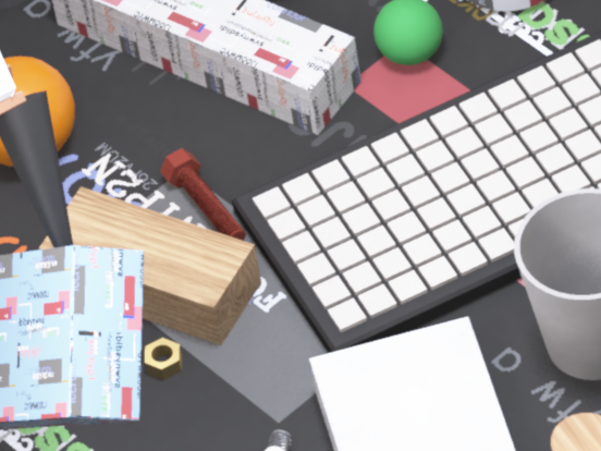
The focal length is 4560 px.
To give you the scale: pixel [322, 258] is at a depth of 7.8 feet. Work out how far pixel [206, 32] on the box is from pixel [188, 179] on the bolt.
about 0.3 feet

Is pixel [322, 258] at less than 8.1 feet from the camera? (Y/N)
Y

